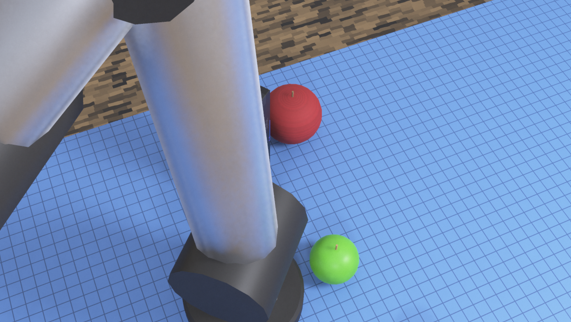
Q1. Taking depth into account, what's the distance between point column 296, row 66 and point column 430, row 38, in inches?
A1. 8.6 inches

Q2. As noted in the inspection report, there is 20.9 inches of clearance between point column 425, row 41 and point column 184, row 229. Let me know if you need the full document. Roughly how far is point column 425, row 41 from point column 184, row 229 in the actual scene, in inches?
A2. 20.9 inches

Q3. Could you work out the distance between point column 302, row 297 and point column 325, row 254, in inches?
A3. 2.4 inches

